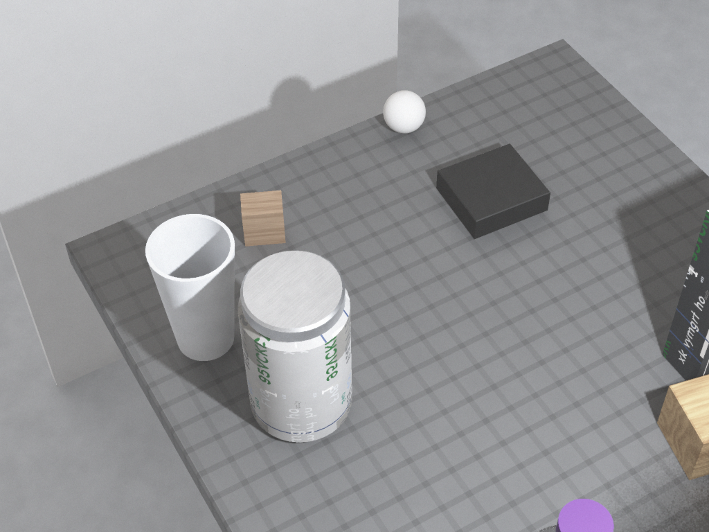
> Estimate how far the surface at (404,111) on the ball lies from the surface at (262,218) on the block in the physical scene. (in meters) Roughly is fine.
0.18 metres
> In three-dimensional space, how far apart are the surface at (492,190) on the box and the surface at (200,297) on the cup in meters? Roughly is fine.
0.3 metres
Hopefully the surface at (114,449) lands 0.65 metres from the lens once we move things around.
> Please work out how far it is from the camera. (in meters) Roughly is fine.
1.69 metres
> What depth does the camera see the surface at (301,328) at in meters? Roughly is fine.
0.84 metres
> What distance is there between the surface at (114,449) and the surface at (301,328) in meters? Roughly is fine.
0.92 metres
